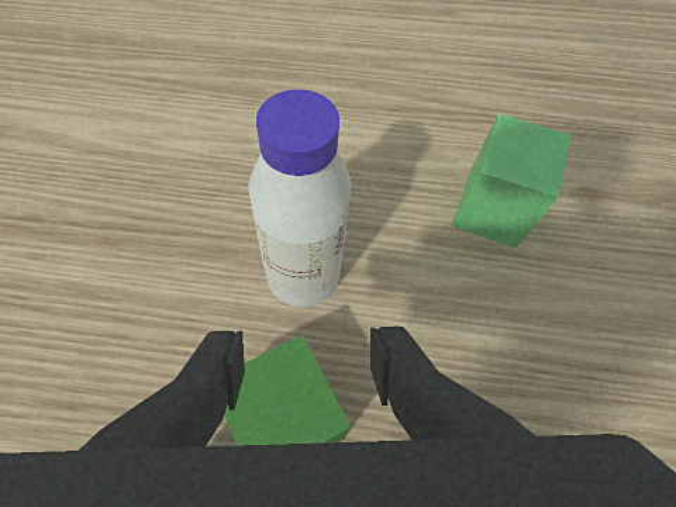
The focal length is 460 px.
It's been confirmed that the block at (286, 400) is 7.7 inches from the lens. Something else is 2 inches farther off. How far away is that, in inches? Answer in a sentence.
That would be 9.7 inches.

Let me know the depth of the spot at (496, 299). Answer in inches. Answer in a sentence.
The camera is separated from the spot at (496, 299) by 10.8 inches.

